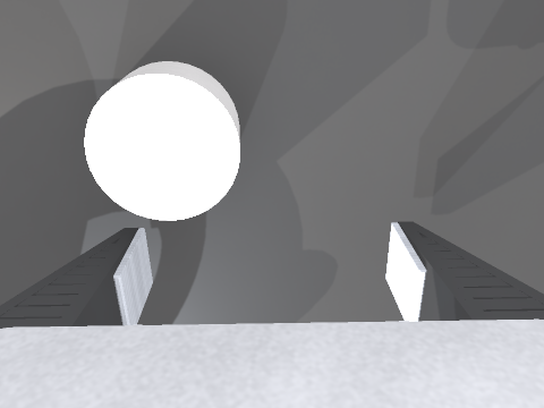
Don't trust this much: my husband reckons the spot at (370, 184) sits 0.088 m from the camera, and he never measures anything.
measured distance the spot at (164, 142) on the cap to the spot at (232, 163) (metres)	0.015
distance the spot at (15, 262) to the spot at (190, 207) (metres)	0.061
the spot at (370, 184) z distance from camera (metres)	0.122
